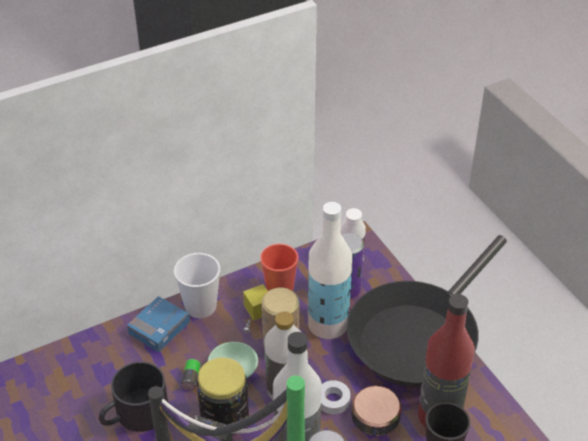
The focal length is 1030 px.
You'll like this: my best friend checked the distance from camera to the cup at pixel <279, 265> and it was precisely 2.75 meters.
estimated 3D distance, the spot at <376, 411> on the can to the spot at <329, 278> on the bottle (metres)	0.33
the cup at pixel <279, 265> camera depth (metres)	2.75
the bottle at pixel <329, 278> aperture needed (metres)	0.1
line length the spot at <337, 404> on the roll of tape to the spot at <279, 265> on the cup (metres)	0.45
